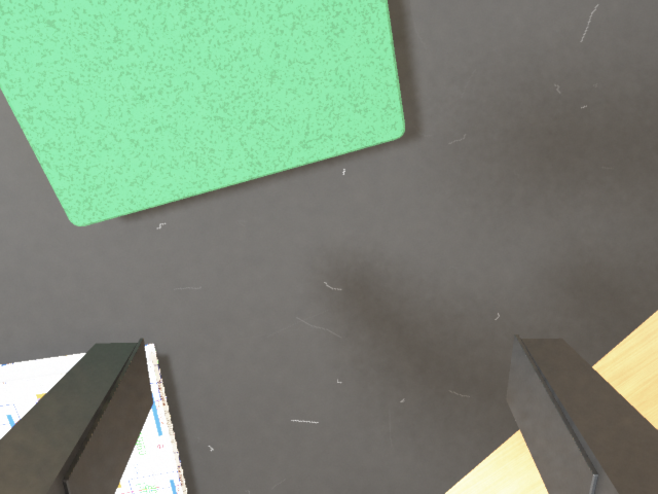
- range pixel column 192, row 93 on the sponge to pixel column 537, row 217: 15.4 centimeters.
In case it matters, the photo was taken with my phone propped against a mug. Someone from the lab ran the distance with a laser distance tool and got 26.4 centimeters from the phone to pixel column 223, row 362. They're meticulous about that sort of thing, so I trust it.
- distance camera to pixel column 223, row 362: 26.4 centimeters.
